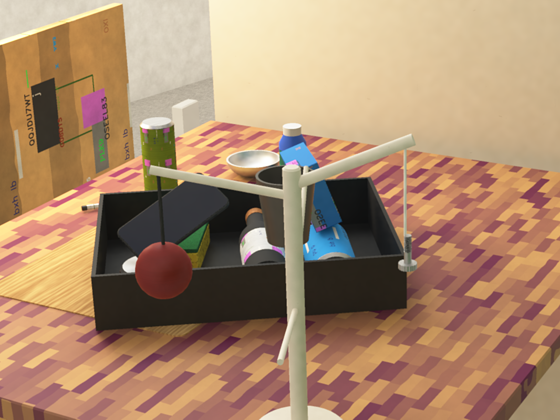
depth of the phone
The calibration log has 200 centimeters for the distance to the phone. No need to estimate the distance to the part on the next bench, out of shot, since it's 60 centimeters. 200 centimeters.
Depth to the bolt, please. 147 centimeters.
